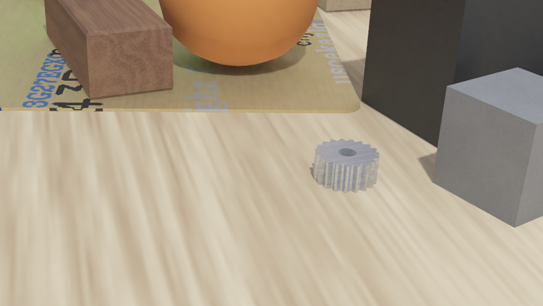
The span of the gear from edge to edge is 2.4 cm.
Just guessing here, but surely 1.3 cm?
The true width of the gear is 2.4 cm.
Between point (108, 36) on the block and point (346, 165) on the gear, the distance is 12.9 cm.
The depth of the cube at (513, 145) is 27.3 cm.
